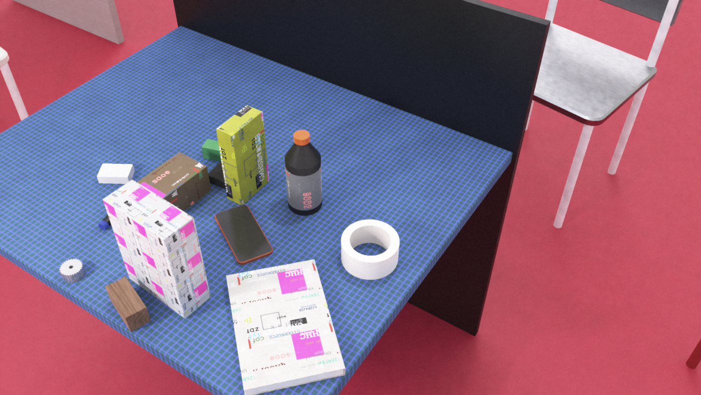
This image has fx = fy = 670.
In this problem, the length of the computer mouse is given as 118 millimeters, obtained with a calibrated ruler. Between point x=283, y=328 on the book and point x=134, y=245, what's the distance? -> Roughly 280 millimeters
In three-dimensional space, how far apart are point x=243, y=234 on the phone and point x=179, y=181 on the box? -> Roughly 168 millimeters
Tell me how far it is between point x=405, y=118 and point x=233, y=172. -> Roughly 469 millimeters
